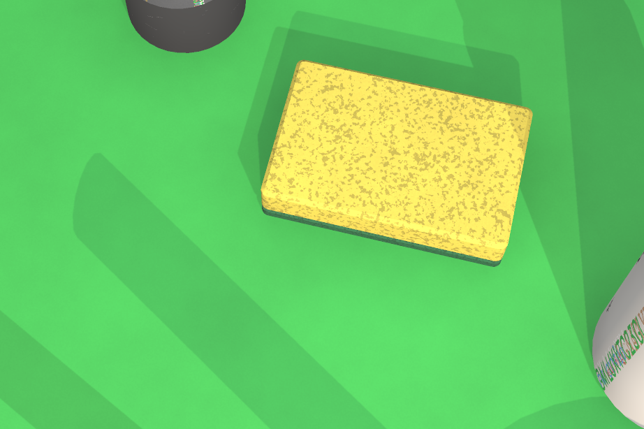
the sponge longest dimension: 0.112m.
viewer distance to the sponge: 0.565m.
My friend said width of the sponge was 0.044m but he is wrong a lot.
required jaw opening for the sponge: 0.076m.
